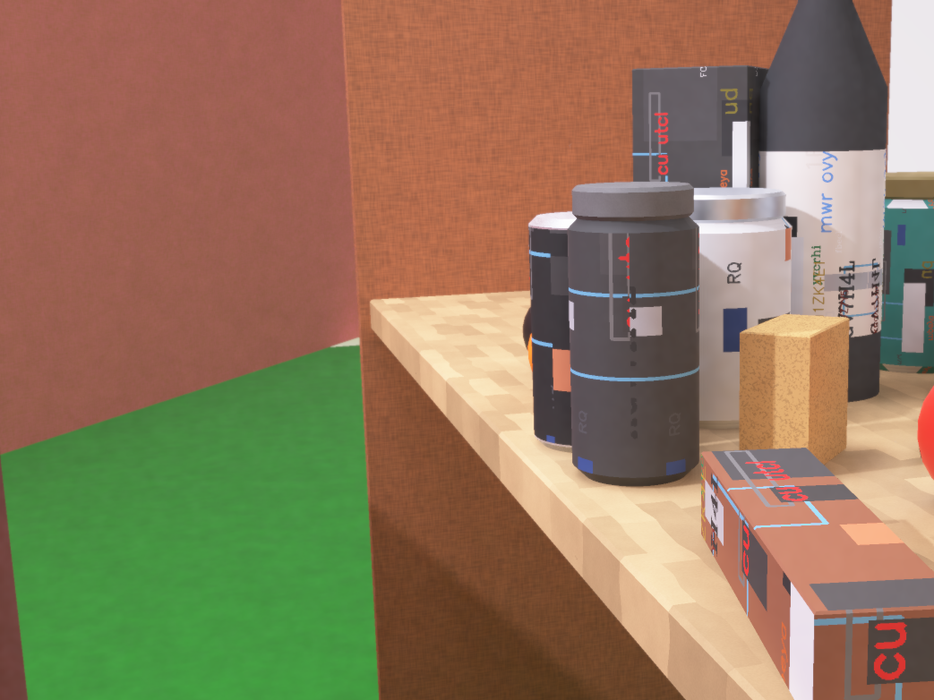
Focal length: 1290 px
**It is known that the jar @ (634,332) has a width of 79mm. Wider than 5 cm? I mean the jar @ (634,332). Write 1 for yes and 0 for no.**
1

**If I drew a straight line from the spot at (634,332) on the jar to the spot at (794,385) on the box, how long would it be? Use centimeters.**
As the crow flies, the spot at (634,332) on the jar to the spot at (794,385) on the box is 11 cm.

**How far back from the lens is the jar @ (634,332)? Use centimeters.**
The camera sees the jar @ (634,332) at a depth of 76.9 cm.

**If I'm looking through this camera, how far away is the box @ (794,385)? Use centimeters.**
The distance between the lens and the box @ (794,385) is 79.8 cm.

